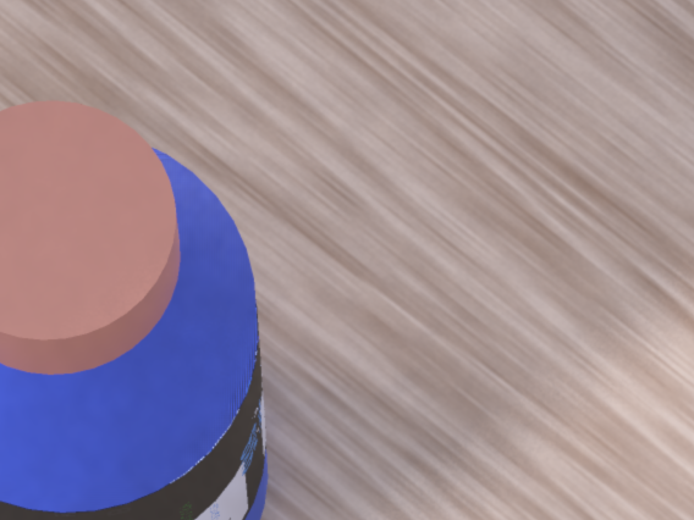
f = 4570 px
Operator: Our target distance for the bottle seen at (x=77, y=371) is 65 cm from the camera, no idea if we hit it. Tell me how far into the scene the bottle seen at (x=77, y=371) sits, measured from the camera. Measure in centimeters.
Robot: 54.4 cm
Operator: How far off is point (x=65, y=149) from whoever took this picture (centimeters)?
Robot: 54 cm
